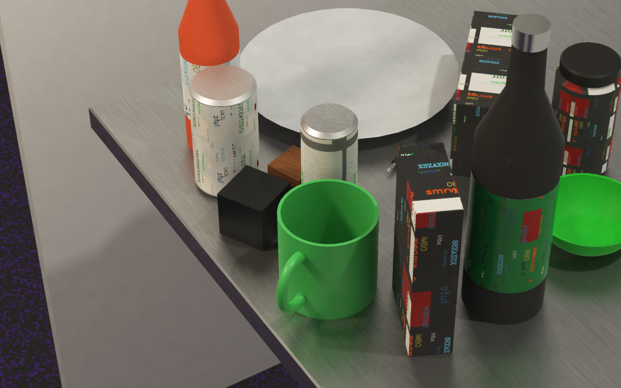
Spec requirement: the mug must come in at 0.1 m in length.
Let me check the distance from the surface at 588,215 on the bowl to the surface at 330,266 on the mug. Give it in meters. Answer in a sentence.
The vector from the surface at 588,215 on the bowl to the surface at 330,266 on the mug has a length of 0.3 m.
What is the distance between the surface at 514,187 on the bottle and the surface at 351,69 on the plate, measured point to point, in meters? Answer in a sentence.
The vector from the surface at 514,187 on the bottle to the surface at 351,69 on the plate has a length of 0.44 m.
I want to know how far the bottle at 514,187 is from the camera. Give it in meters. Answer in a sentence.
Relative to the camera, the bottle at 514,187 sits at a depth of 1.2 m.
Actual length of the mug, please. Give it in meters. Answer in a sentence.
The longest visible dimension of the mug is 0.13 m.
